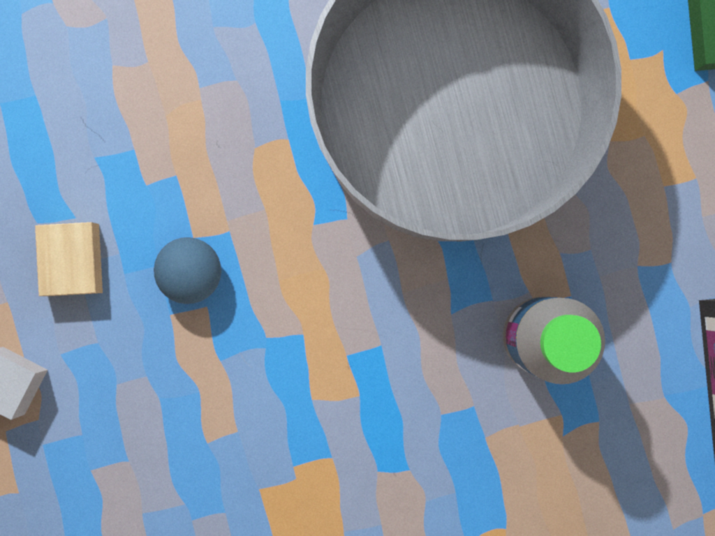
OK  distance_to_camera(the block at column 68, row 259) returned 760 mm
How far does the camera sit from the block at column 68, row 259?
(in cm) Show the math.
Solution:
Distance from the camera: about 76.0 cm (from the question)
So the depth is 76.0 cm.
